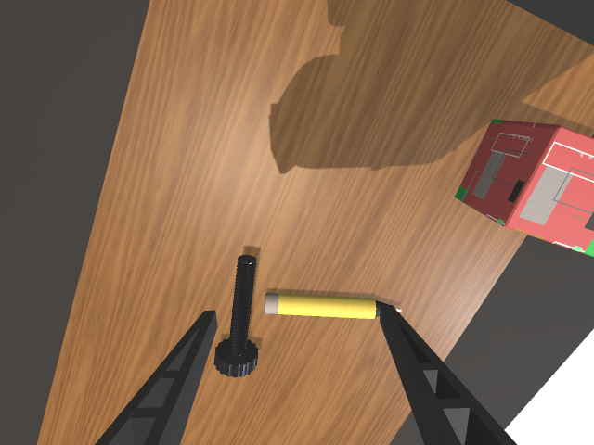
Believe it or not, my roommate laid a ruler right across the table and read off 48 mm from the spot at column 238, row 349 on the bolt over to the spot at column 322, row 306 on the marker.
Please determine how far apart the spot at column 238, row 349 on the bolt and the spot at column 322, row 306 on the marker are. 48 mm
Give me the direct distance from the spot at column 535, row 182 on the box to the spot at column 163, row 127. about 150 mm
